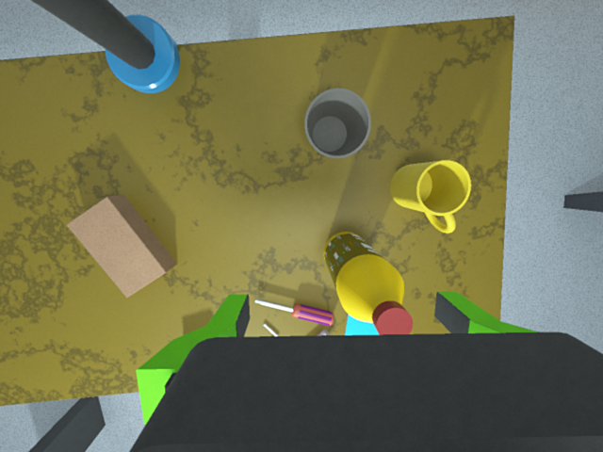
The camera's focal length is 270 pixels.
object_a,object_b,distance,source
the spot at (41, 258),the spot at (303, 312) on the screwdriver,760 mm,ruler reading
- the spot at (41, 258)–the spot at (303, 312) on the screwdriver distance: 760 mm.
